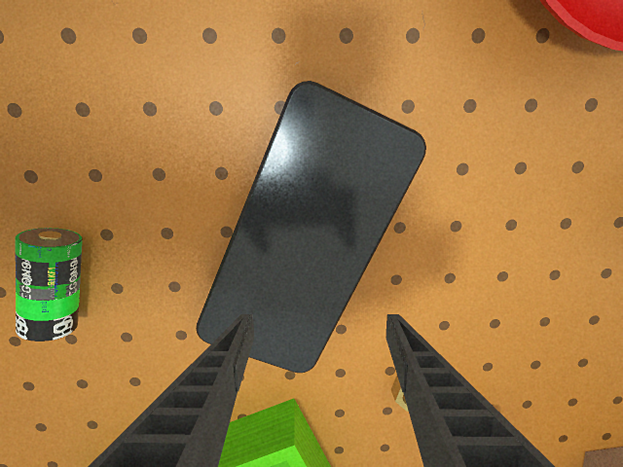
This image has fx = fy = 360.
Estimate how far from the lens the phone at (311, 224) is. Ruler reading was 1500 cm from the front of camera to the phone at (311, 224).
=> That 1500 cm doesn't fit this picture. I'd estimate 18.3 cm.
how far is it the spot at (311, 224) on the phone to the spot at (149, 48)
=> 10.8 cm
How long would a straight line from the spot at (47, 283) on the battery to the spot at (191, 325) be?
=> 7.2 cm
